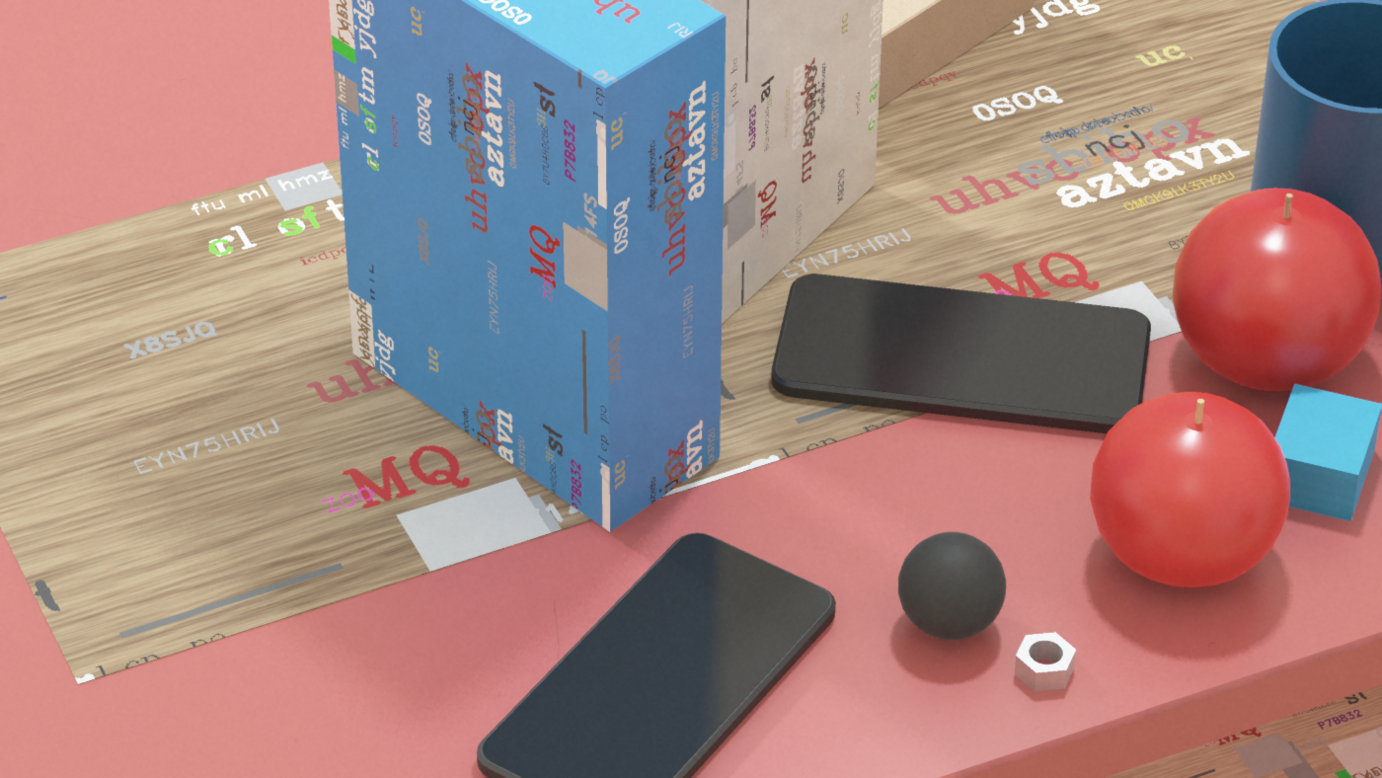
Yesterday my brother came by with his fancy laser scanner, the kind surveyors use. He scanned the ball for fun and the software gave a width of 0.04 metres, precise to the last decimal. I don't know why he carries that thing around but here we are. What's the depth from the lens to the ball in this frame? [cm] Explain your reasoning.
True size ≈ 4.0 cm (as stated)
Edge pixels: (914, 547), (989, 623)
Apparent size = √((989 − 914)² + (623 − 547)²) = 107 px
Focal length ≈ 3920 px
Distance from the camera = focal length × true size ÷ apparent size = 3920 × 4.0 ÷ 107 = 146.5 cm
